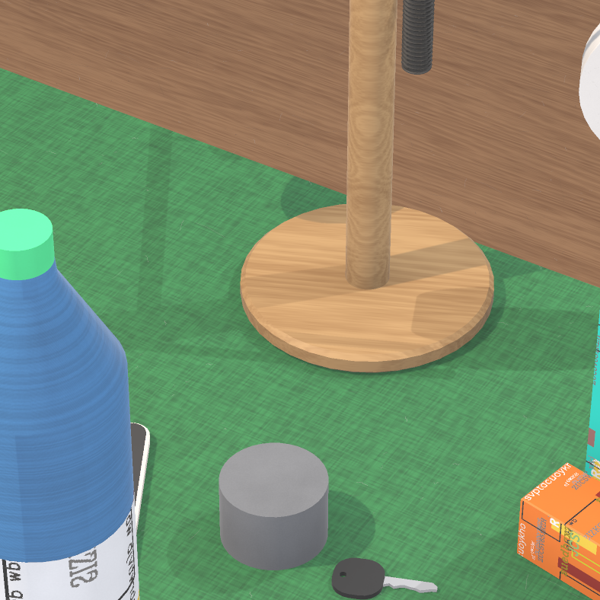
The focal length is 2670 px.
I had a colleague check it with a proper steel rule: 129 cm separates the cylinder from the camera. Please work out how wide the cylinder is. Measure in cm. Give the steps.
Depth = 129.0 cm (from the question)
Endpoints: (219, 506), (327, 506)
Size in the image = 327 - 219 = 108 px
True size = depth × size in the image / focal length = 129.0 × 108 / 2670 = 5.2 cm
